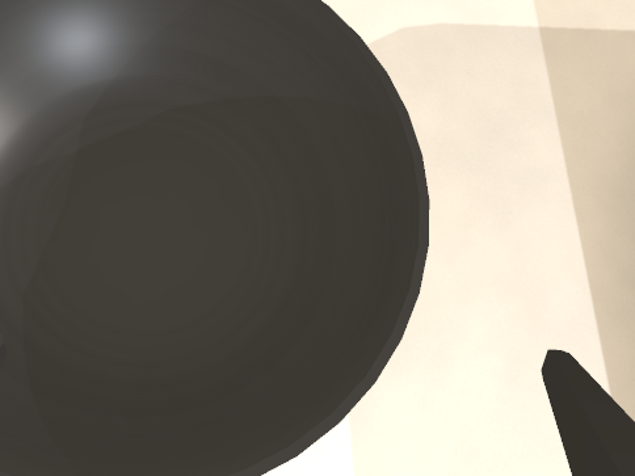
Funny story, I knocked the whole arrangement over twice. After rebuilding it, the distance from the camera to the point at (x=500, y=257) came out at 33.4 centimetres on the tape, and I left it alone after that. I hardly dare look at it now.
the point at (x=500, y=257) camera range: 33.4 centimetres
